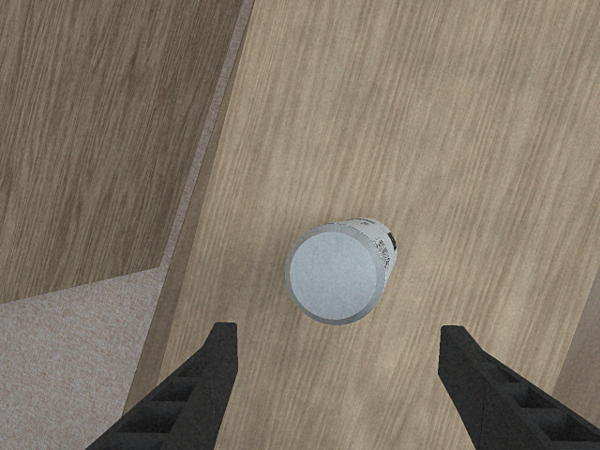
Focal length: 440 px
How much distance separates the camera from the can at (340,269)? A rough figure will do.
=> 0.22 meters
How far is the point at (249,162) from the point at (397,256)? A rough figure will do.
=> 0.15 meters
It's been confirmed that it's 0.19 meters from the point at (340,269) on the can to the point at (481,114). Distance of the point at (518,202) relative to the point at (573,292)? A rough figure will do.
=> 0.08 meters
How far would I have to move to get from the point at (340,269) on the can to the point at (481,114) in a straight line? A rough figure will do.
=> 0.19 meters
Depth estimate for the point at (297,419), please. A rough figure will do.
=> 0.38 meters
